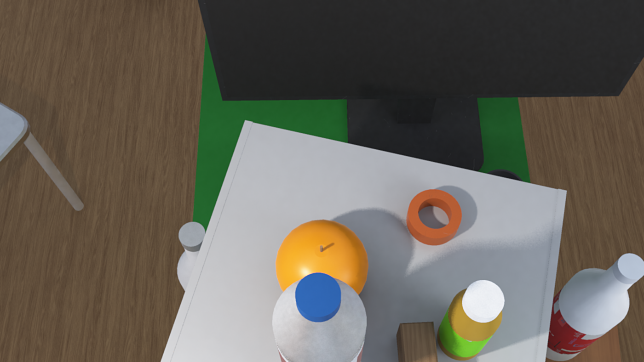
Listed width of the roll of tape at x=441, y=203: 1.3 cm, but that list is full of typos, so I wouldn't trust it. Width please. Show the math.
Distance from the camera ≈ 71.0 cm
Opposite edges: (408, 210), (459, 224)
Size in pixels = √((459 - 408)² + (224 - 210)²) = 53 px
Focal length ≈ 740 px
True size = distance from the camera · size in pixels / focal length = 71.0 · 53 / 740 = 5.1 cm
